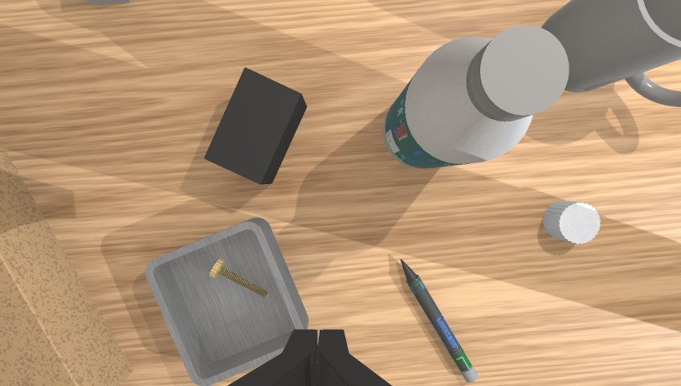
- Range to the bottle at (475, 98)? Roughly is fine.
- approximately 13cm
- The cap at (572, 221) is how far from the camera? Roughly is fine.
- approximately 25cm
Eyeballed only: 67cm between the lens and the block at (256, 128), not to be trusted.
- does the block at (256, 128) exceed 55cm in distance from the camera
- no
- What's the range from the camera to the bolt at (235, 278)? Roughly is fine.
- approximately 25cm
